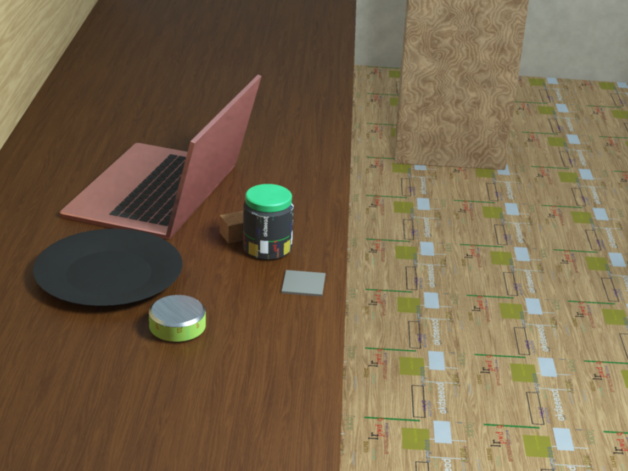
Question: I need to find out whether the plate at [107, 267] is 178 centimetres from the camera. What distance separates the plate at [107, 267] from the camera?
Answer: 188 centimetres

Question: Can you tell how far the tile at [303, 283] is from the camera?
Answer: 186 centimetres

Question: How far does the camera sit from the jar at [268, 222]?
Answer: 189 centimetres

